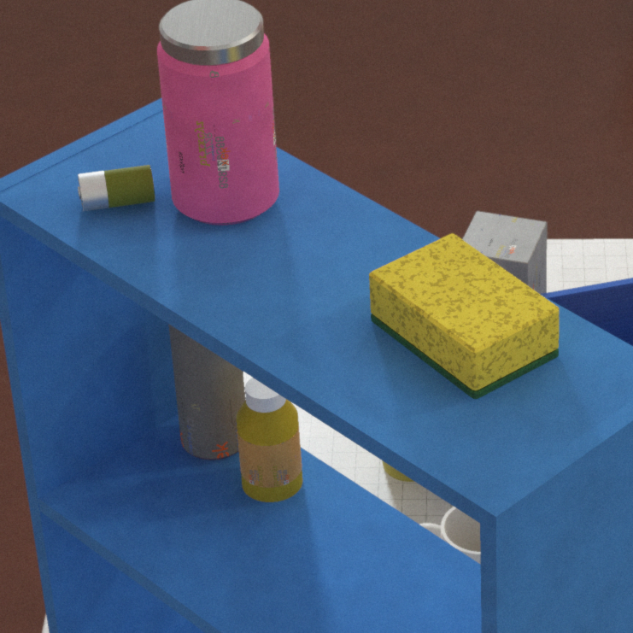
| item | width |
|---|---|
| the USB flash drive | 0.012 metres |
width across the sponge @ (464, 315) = 0.08 metres
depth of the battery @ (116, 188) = 1.7 metres
